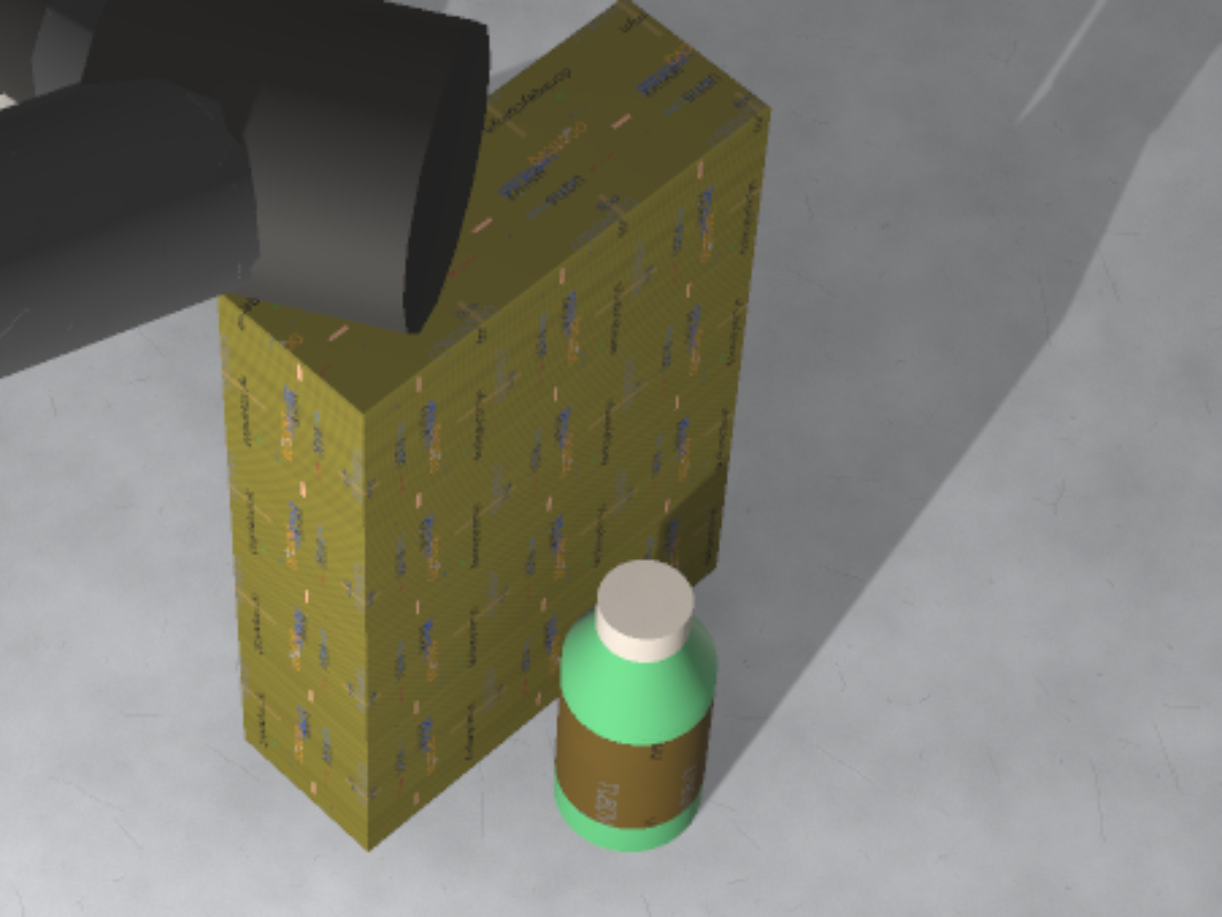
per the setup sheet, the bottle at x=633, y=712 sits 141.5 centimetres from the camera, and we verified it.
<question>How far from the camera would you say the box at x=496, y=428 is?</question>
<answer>About 133.7 centimetres.</answer>
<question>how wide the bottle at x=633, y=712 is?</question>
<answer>About 5.4 centimetres.</answer>
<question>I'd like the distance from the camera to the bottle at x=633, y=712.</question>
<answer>141.5 centimetres.</answer>
